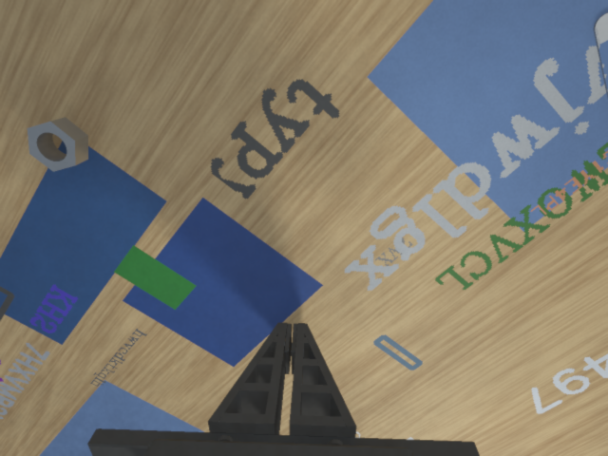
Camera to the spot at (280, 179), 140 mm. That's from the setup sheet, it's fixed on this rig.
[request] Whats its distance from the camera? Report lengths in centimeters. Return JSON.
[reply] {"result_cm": 14}
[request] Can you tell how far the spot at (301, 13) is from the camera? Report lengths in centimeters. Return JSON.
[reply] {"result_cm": 11.5}
